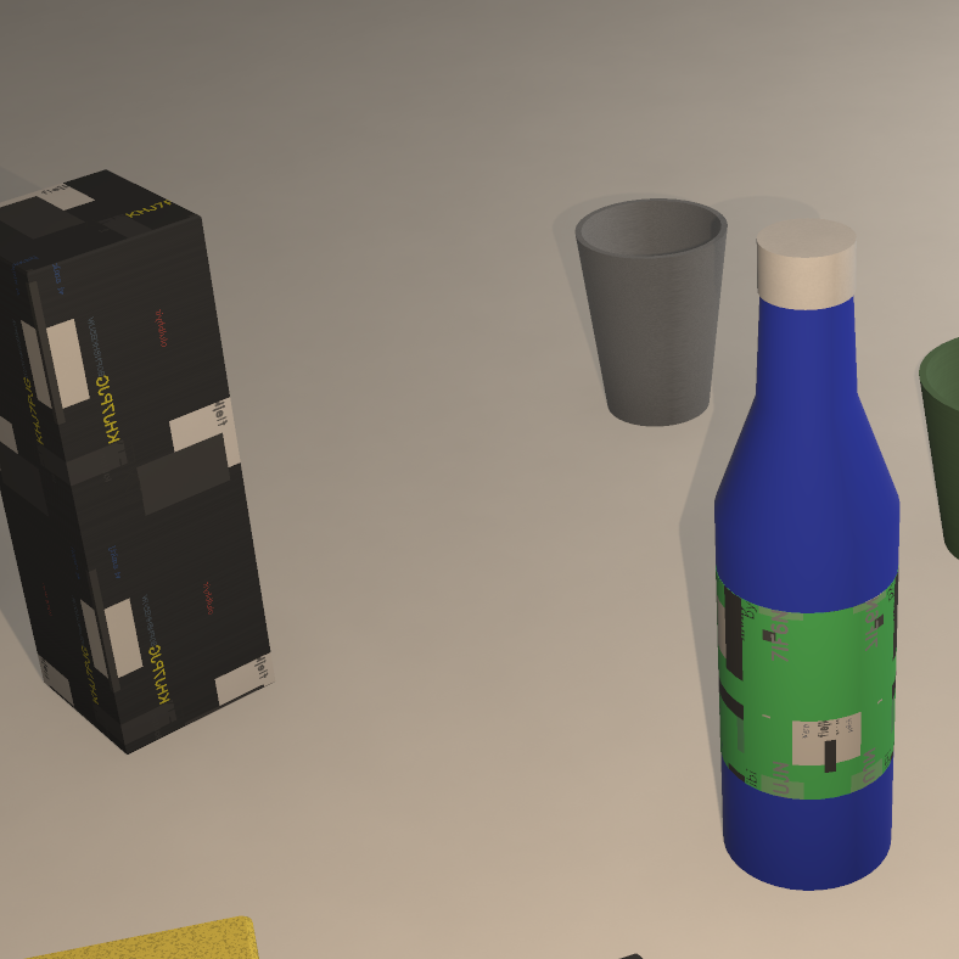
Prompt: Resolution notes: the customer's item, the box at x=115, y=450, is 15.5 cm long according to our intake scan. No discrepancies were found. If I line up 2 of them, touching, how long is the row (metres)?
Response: 0.31 meters

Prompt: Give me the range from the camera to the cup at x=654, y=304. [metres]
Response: 0.693 meters

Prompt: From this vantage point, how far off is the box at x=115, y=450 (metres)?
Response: 0.533 meters

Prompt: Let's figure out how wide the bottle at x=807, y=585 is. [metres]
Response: 0.042 meters

